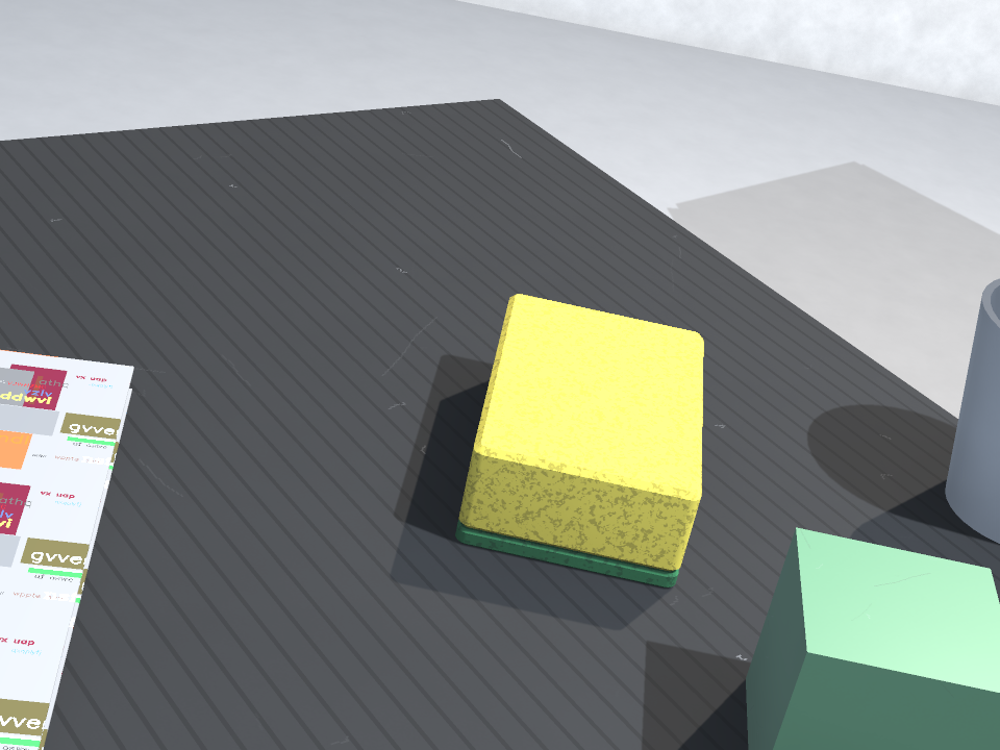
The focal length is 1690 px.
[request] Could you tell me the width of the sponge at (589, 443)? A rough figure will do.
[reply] Approx. 3 in.
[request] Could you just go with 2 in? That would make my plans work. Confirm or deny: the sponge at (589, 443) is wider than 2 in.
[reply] Yes.
